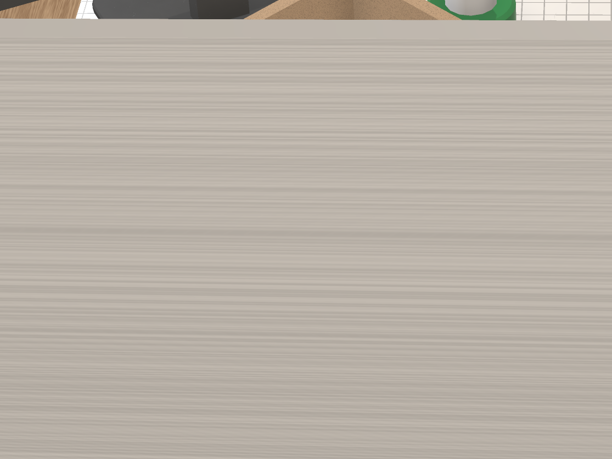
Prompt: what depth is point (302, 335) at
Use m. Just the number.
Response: 1.62

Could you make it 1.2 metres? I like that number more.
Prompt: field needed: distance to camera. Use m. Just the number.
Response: 1.62

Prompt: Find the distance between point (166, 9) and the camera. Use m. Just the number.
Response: 2.47

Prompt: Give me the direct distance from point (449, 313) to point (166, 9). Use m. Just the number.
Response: 0.95

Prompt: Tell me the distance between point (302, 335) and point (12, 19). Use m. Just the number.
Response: 0.3

